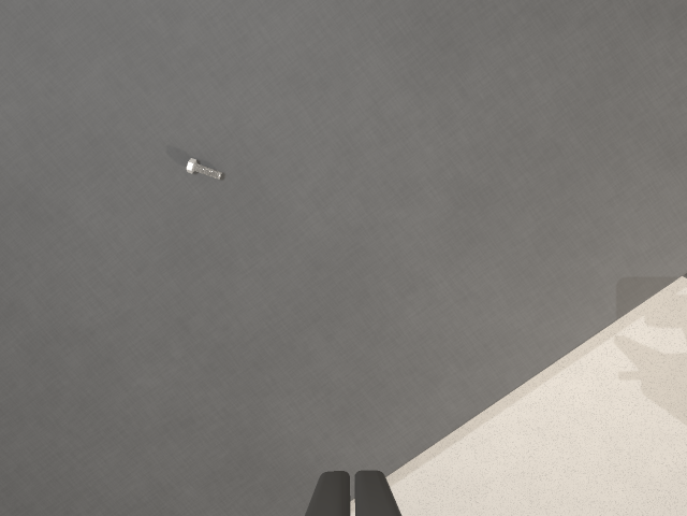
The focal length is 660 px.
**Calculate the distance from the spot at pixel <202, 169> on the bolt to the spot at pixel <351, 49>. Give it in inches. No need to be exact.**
5 inches

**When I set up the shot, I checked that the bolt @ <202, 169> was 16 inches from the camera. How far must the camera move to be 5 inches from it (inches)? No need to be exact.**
11 inches

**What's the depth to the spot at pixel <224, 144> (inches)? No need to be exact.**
16 inches

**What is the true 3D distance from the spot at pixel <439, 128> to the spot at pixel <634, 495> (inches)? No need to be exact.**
53 inches

